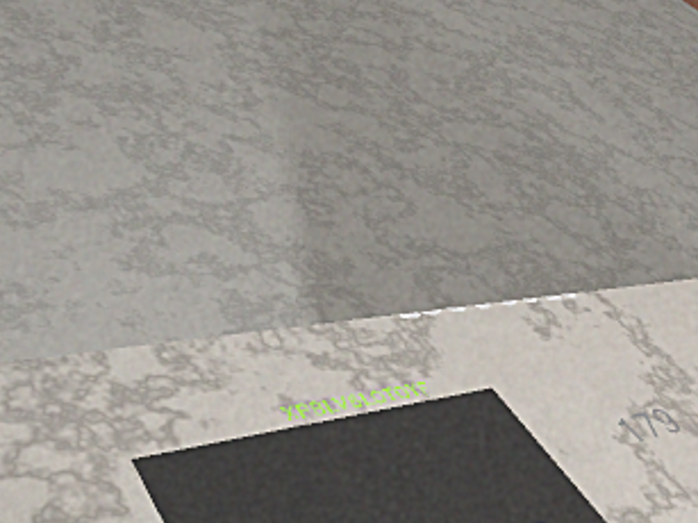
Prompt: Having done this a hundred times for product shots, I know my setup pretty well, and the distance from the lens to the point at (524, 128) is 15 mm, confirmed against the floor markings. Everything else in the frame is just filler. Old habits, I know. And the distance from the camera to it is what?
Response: Roughly 2815 mm. The 15 mm figure must have the wrong number or unit.

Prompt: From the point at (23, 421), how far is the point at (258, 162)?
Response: 1857 mm

